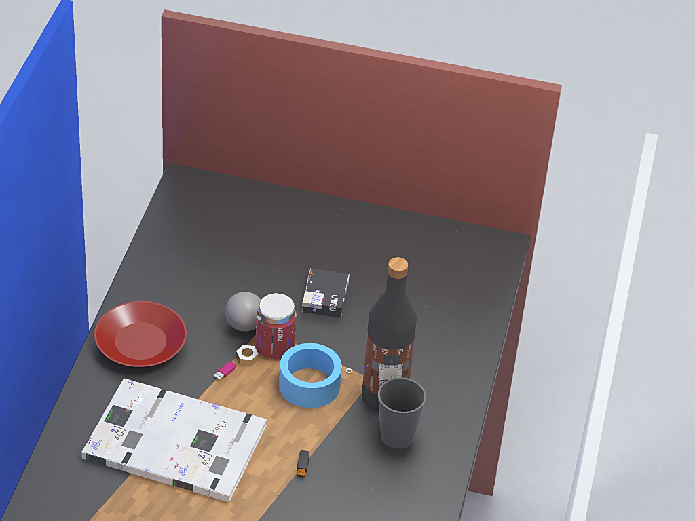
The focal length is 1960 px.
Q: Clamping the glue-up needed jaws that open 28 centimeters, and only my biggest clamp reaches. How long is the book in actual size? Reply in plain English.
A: It's 25 centimeters long.
